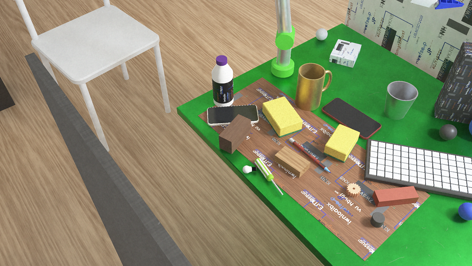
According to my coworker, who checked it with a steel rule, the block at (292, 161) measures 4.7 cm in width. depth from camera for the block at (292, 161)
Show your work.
True span: about 4.7 cm, as given
Opposite edges: (286, 169), (297, 153)
Apparent span = sqrt((297 - 286)^2 + (169 - 153)^2) = 19 px
Focal length: about 420 px
Distance from the camera = focal length * true span / apparent span = 420 * 4.7 / 19 = 103.9 cm
